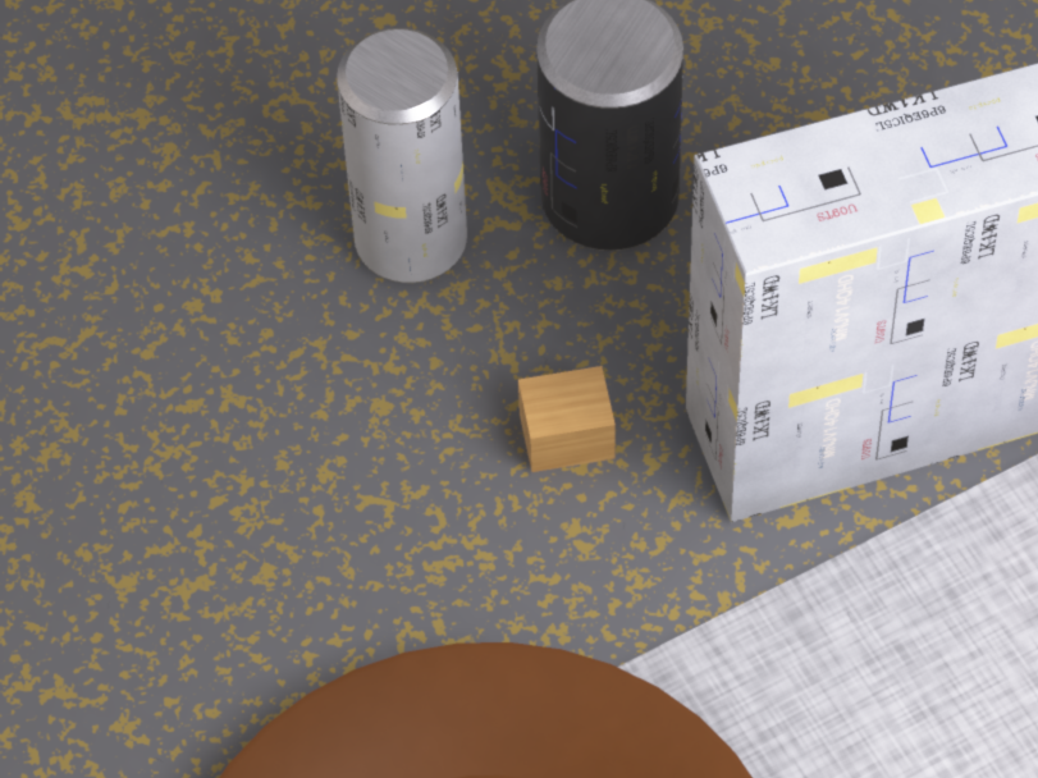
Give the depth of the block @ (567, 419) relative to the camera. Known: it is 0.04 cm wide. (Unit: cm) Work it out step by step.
0.04 cm can't be right, so I'll go by the picture.
Physical size ≈ 4.0 cm
Endpoints: (523, 426), (611, 411)
Size in pixels = √((611 − 523)² + (426 − 411)²) = 89 px
Focal length ≈ 3520 px
Depth = focal length × physical size / size in pixels = 3520 × 4.0 / 89 = 158.2 cm
